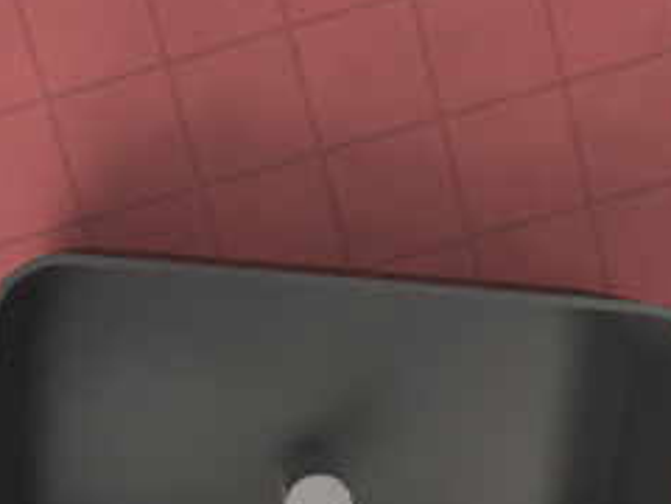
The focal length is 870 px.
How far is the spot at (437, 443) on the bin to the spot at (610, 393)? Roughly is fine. 8 cm
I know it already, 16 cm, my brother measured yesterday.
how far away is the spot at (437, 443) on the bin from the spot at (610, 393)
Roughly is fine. 16 cm
